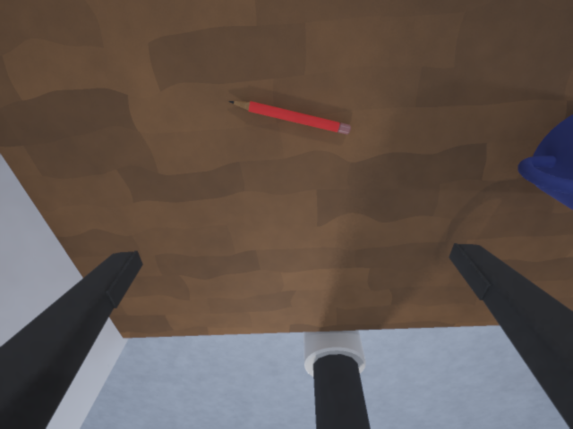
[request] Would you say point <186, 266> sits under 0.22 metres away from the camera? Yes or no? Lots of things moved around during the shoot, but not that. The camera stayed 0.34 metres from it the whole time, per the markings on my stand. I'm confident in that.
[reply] no
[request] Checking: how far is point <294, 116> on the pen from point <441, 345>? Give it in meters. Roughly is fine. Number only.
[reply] 1.67
